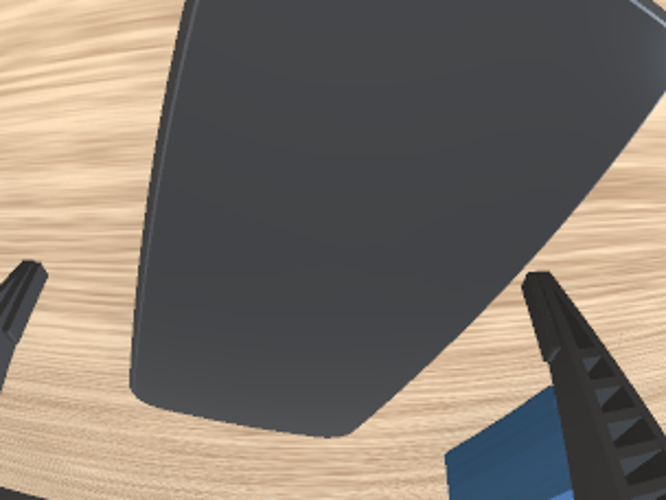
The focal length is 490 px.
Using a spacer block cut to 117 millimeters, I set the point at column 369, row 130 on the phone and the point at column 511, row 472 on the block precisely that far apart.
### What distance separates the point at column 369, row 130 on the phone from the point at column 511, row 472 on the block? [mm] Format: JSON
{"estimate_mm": 117}

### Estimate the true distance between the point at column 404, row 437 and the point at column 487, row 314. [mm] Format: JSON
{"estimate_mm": 70}

